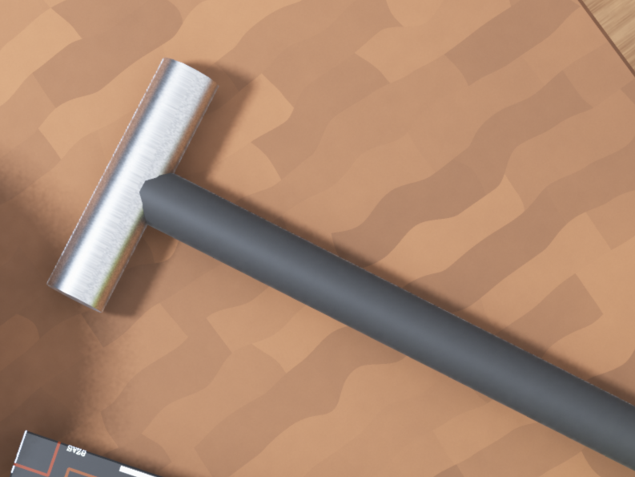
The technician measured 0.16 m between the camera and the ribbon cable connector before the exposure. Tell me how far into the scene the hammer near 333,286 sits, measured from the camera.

About 1.3 m.

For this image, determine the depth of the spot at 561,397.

About 1.3 m.

